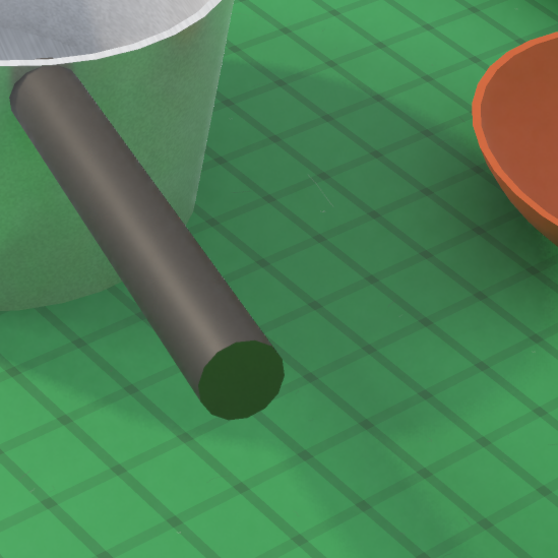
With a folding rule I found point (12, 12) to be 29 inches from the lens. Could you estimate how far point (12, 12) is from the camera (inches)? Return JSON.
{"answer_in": 29}
